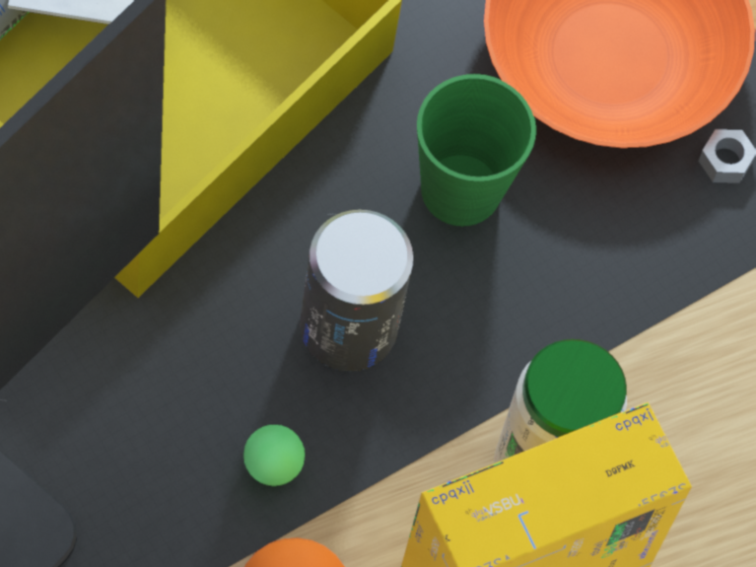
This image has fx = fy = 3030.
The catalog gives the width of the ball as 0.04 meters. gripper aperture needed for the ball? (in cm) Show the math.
Physical size = 4.0 cm (your figure)
There's nothing to calculate: the width is 4.0 cm.
